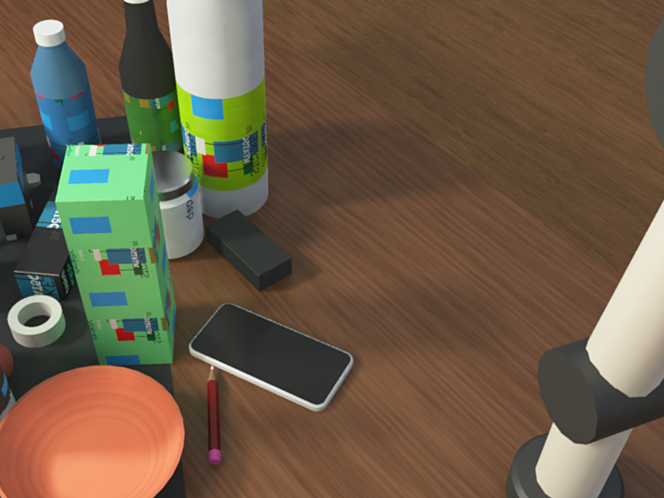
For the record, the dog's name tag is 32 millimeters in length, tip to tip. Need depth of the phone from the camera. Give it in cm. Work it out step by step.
Physical span: about 14.5 cm
Endpoints: (204, 324), (339, 386)
Span in the image = sqrt((339 - 204)^2 + (386 - 324)^2) = 149 px
Focal length: about 860 px
Depth = focal length * physical span / span in the image = 860 * 14.5 / 149 = 83.7 cm
